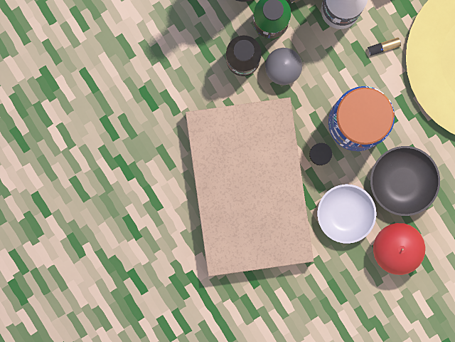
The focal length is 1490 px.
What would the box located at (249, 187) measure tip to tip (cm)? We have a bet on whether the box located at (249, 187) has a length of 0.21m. Roughly 25 centimeters at its longest.
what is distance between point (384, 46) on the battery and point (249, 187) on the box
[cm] Roughly 30 centimeters in a straight line.
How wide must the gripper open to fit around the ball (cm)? Close to 5 centimeters.
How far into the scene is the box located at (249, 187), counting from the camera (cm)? Roughly 225 centimeters.
